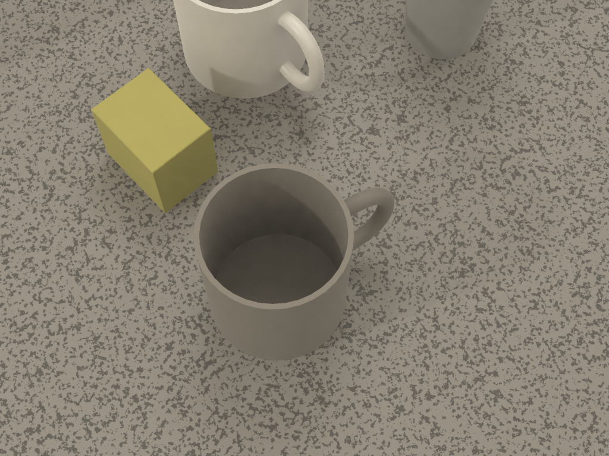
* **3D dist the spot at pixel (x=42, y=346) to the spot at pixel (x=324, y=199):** 19.7 cm.
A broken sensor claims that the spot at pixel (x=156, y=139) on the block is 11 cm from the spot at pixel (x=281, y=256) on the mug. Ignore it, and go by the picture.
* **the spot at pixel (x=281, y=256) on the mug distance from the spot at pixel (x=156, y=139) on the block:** 10.7 cm.
